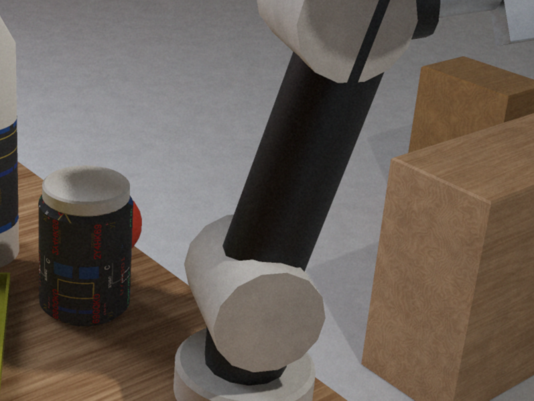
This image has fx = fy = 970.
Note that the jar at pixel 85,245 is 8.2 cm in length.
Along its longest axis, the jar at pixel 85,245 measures 8.2 cm.
